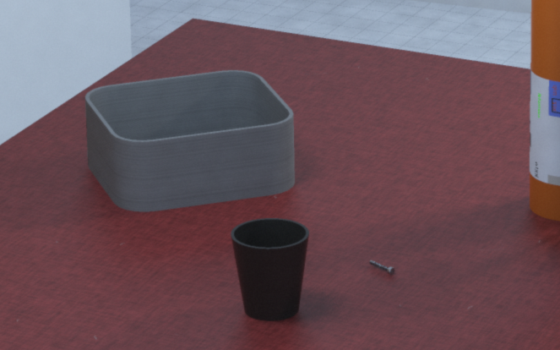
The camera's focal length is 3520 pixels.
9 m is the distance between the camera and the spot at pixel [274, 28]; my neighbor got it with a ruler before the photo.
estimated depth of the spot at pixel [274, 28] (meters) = 9
